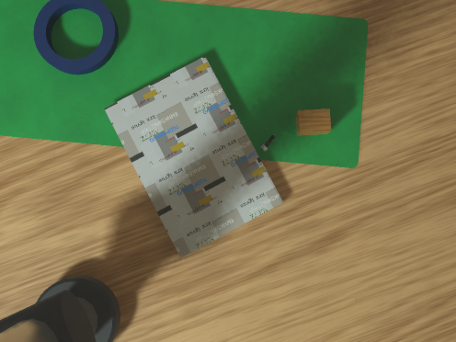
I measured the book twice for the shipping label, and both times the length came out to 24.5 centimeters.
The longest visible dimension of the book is 24.5 centimeters.
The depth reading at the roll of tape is 98.2 centimeters.
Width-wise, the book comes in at 16.6 centimeters.
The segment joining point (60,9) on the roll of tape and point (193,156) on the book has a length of 30 centimeters.
